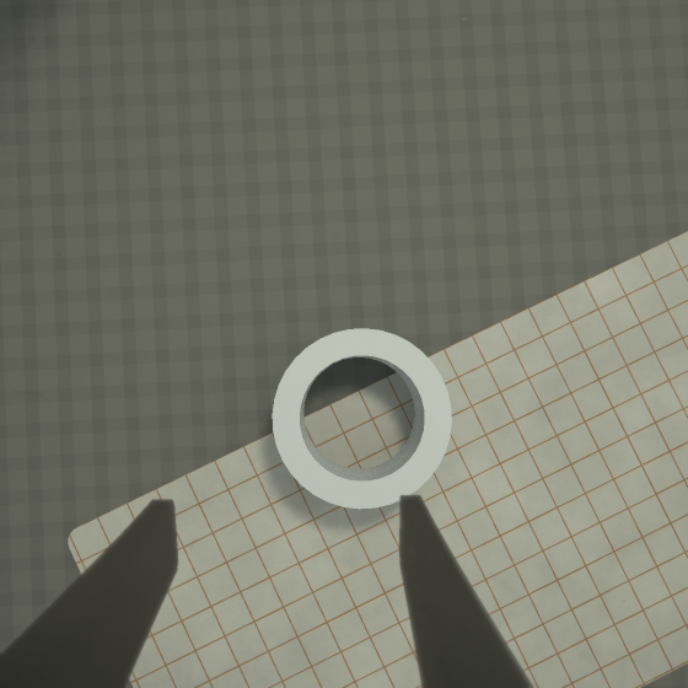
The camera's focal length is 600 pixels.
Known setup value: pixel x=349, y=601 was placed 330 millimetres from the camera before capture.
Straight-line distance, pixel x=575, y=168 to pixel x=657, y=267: 73 millimetres.
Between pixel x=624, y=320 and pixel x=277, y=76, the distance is 241 millimetres.
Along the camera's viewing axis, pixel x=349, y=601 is 330 millimetres out.
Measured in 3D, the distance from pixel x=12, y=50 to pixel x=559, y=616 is 441 millimetres.
